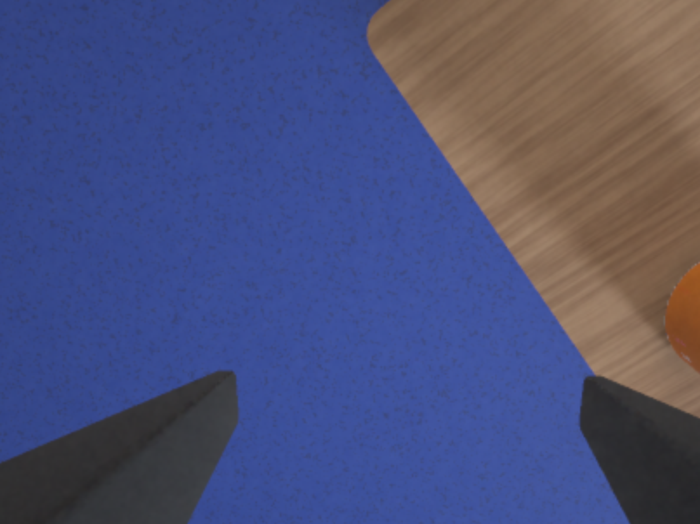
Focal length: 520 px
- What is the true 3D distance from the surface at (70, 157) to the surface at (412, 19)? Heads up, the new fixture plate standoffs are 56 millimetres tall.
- My estimate is 177 millimetres.
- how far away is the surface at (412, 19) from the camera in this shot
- Maybe 236 millimetres.
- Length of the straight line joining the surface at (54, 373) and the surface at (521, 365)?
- Approximately 259 millimetres.
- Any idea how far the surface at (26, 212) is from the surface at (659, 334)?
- That's roughly 330 millimetres.
